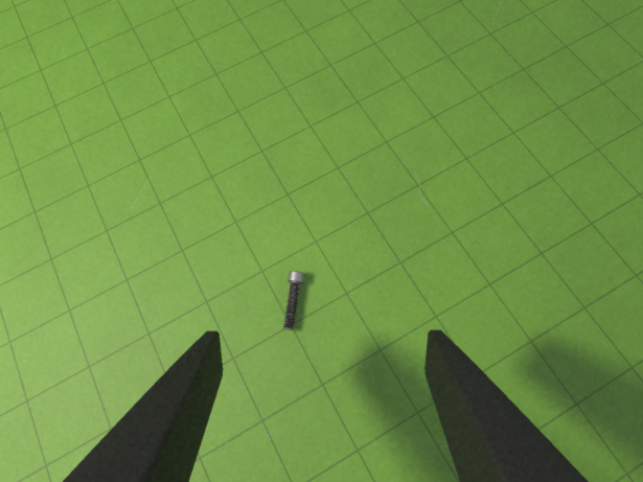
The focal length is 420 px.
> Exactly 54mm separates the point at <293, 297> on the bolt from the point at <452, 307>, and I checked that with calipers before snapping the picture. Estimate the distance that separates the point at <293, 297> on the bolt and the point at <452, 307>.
The segment joining the point at <293, 297> on the bolt and the point at <452, 307> has a length of 54mm.
